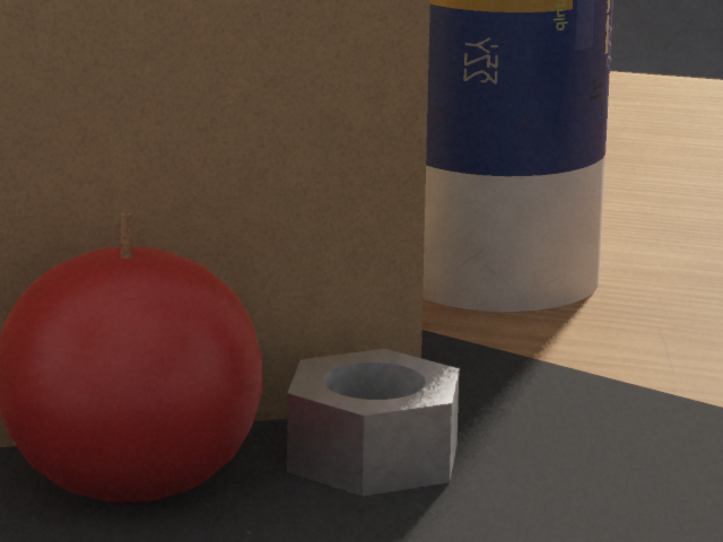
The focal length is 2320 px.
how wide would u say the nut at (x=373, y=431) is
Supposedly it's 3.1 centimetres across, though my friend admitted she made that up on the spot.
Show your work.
Depth ≈ 54.1 cm
Endpoints: (287, 422), (456, 422)
Size in pixels = 456 − 287 = 169 px
Physical size = depth × size in pixels / focal length = 54.1 × 169 / 2320 = 3.9 cm
